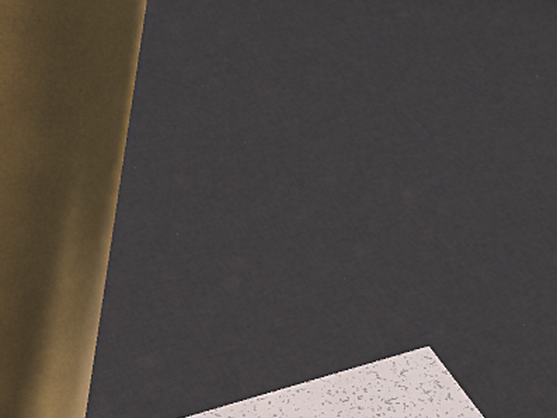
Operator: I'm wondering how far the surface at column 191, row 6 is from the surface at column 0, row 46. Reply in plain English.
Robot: I get 278.5 centimetres.
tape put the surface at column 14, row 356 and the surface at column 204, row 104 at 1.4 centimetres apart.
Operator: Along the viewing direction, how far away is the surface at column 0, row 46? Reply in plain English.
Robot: That's 45.3 centimetres.
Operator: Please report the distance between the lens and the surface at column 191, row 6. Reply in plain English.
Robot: About 320.8 centimetres.
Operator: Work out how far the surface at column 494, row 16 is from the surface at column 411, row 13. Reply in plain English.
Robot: It comes to 18.4 centimetres.
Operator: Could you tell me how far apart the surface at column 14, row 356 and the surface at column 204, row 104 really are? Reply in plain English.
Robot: It looks closer to 238.9 centimetres, so I'd double-check that 1.4 centimetres.
